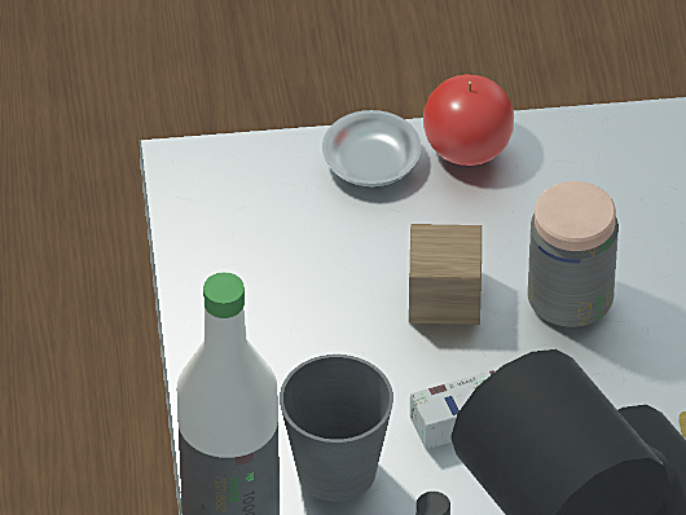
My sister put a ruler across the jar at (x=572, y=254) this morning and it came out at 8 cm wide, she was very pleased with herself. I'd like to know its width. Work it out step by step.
Real span = 8.0 cm (given)
Answer: 8.0 cm
